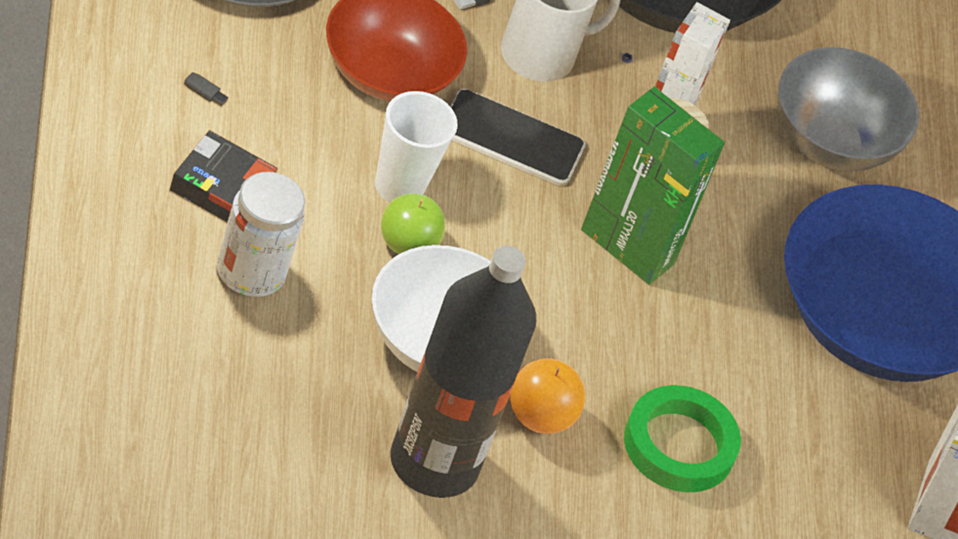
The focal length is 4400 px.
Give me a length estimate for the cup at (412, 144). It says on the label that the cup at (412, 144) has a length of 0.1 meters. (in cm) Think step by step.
True size ≈ 10.0 cm (your figure)
Answer: 10.0 cm
